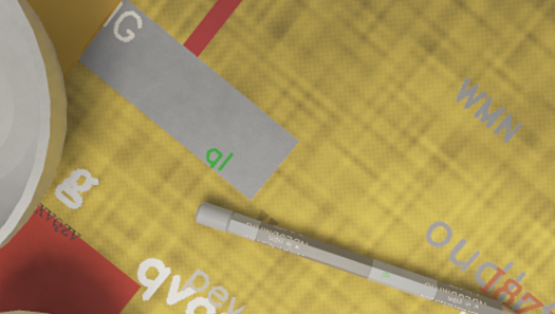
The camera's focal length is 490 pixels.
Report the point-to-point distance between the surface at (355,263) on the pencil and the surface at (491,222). 2.2 inches
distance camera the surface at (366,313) 7.6 inches
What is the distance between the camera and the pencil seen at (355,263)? 7.2 inches
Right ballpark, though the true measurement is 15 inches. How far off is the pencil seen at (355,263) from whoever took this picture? 15 inches
